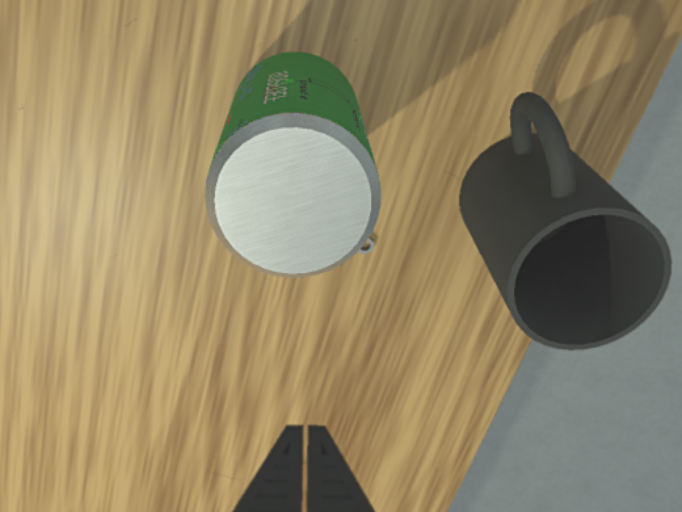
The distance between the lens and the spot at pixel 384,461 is 0.48 m.
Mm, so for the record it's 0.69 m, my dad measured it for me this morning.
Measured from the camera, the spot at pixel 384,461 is 0.69 m away.
